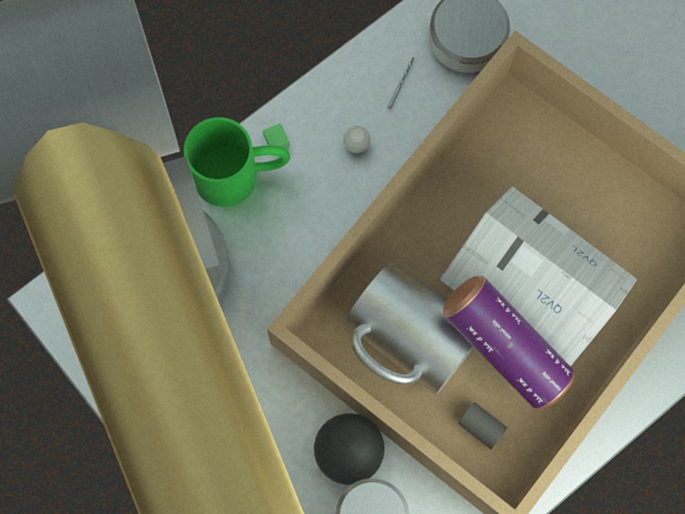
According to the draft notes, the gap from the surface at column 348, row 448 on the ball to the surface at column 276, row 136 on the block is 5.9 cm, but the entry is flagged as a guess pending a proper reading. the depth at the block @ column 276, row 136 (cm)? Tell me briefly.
Somewhere near 133.9 cm.

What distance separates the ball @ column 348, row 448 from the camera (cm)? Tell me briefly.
120.1 cm from the camera.

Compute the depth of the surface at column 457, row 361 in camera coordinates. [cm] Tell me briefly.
Approximately 120.9 cm.

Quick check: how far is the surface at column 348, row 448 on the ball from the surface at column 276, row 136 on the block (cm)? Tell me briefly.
Just about 34.5 cm.

